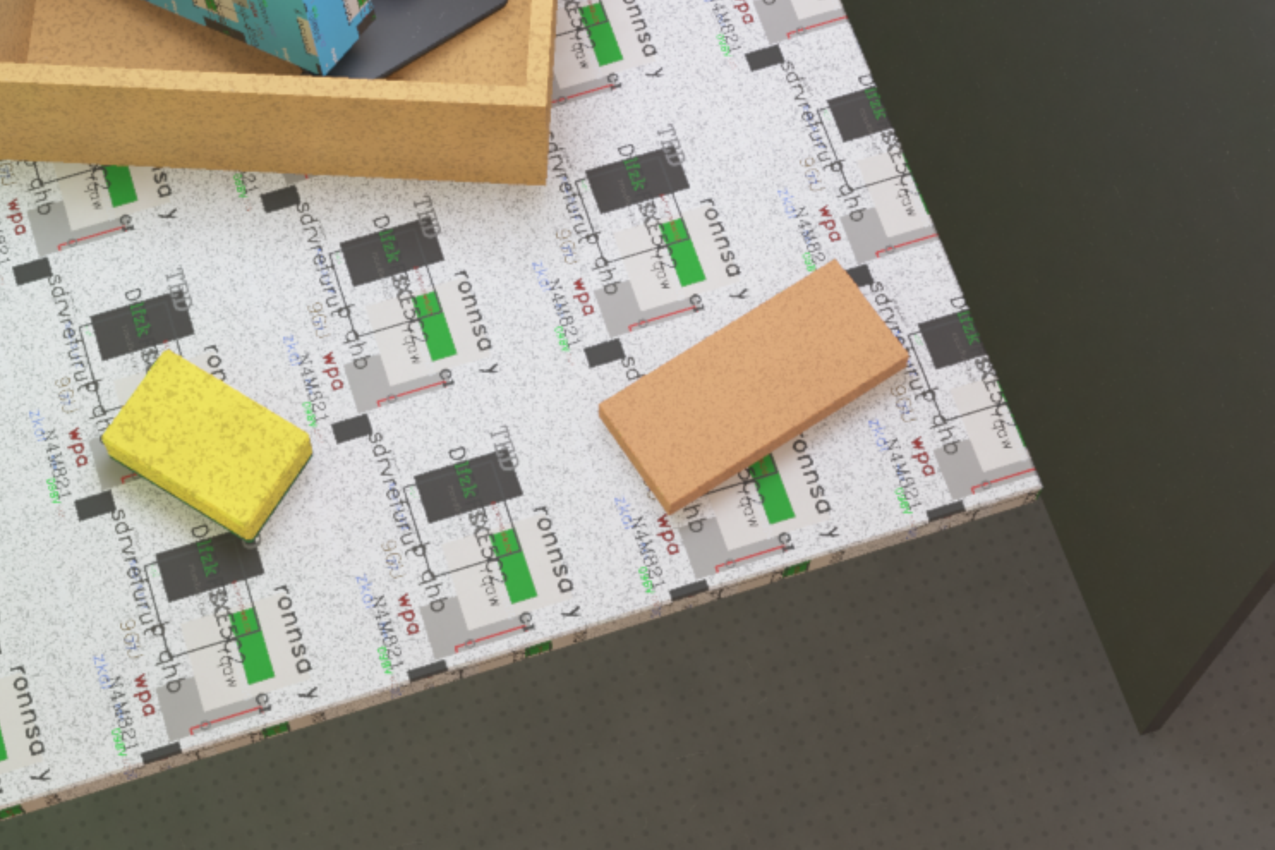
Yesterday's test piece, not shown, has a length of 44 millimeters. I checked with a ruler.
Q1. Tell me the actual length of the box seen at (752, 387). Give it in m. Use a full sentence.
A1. The overall length of the box seen at (752, 387) works out to 0.19 meters.

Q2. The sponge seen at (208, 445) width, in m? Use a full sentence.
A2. The sponge seen at (208, 445) measures 0.08 meters across.

